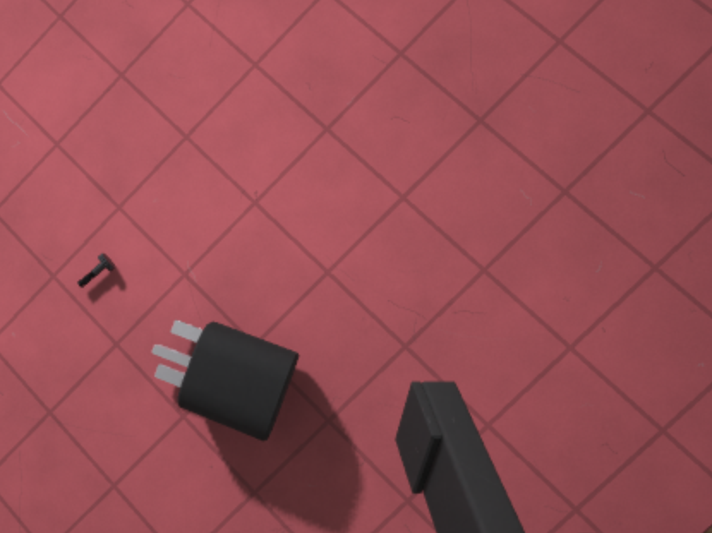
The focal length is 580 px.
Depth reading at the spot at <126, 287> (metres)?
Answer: Around 0.267 m.
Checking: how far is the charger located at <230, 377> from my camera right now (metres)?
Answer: Around 0.229 m.
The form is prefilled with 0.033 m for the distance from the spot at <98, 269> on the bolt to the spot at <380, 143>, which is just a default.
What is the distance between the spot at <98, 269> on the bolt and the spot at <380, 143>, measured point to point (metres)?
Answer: Around 0.147 m.
